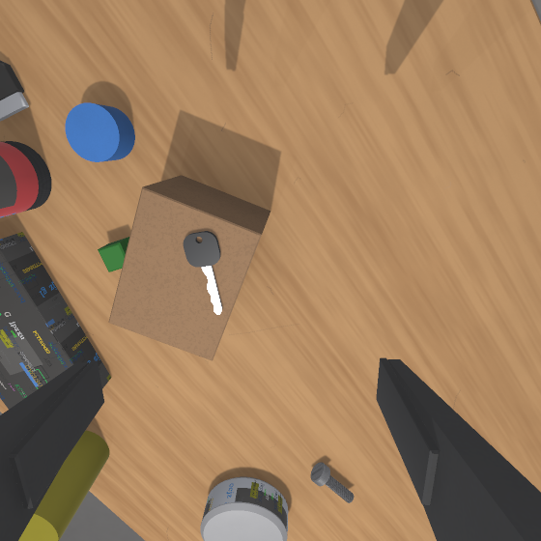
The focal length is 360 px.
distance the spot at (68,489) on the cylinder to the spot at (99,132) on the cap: 29.3cm
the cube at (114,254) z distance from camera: 26.8cm
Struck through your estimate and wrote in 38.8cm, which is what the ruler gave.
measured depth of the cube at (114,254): 38.8cm
